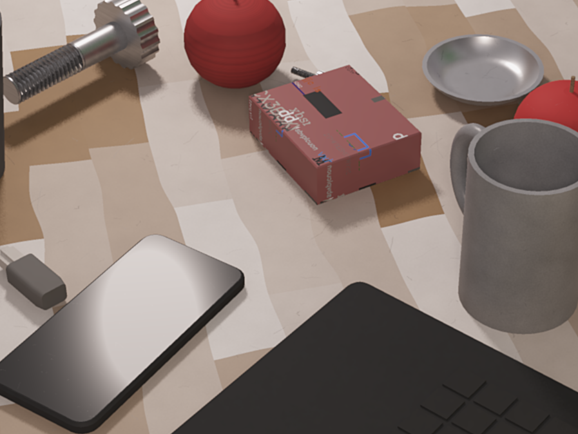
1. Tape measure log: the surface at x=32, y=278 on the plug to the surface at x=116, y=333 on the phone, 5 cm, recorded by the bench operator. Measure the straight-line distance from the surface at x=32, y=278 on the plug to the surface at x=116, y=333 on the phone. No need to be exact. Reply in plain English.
Using the given value, 5 cm.
